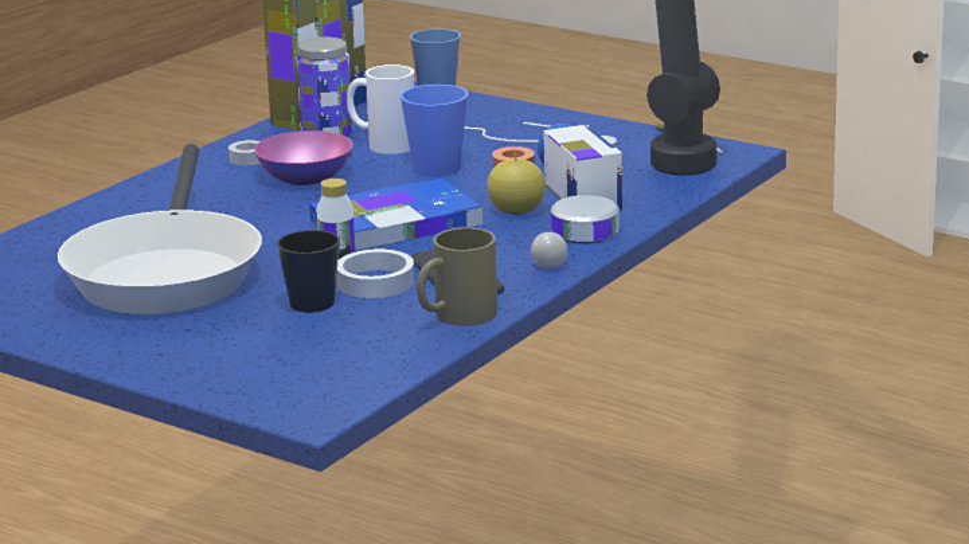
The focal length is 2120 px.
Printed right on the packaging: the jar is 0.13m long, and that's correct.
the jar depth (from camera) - 2.96m.
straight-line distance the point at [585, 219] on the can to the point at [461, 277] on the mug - 0.28m.
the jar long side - 0.13m.
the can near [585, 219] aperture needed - 0.08m.
